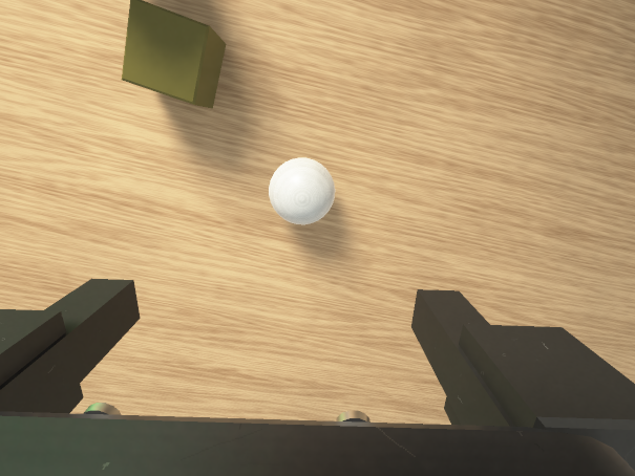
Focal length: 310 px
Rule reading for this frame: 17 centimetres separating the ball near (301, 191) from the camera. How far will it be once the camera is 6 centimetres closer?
11 centimetres
